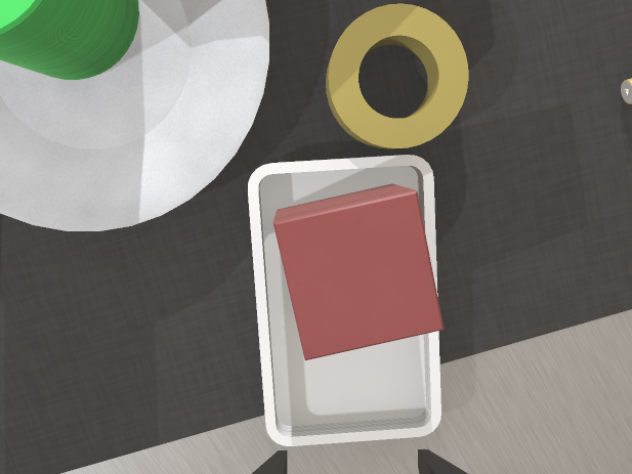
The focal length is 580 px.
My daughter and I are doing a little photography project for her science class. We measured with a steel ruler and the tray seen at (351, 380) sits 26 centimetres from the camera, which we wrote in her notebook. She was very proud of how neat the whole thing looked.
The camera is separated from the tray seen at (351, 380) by 26 centimetres.
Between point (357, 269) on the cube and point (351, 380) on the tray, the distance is 7.9 centimetres.
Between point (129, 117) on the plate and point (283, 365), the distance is 12.6 centimetres.
